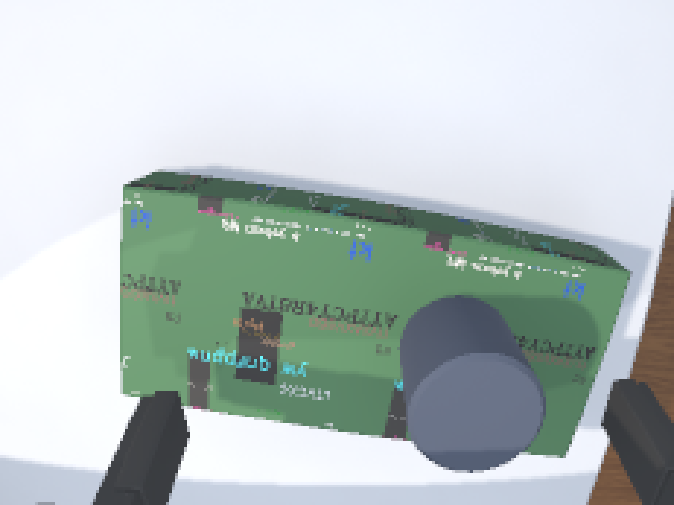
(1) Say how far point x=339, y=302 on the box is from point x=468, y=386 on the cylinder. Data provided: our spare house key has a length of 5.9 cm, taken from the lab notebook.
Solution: Somewhere around 4.6 cm.
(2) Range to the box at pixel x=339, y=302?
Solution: Roughly 14.8 cm from the viewpoint.
